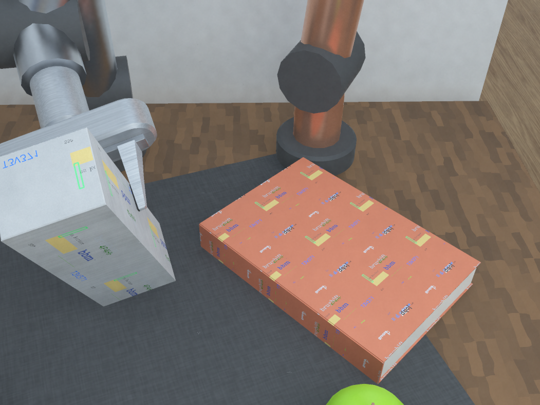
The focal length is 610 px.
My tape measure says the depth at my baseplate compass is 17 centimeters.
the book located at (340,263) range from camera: 62.2 centimeters
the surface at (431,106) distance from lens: 91.2 centimeters
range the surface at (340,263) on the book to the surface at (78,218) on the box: 29.1 centimeters
